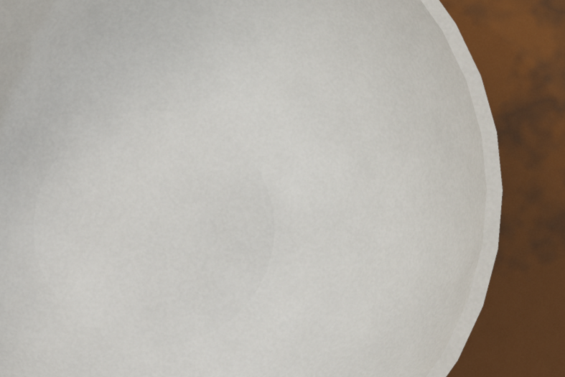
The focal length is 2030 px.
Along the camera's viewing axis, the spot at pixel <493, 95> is 17.5 inches out.
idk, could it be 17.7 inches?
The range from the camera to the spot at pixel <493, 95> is 17.5 inches.
